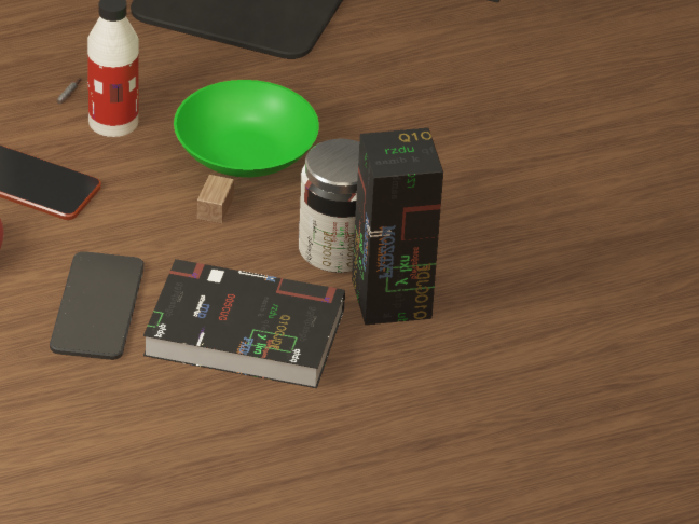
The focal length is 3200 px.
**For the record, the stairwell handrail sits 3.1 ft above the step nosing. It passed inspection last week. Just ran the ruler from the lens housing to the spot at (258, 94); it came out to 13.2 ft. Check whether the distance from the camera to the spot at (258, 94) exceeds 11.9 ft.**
Yes.

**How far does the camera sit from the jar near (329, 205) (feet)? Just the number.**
12.3

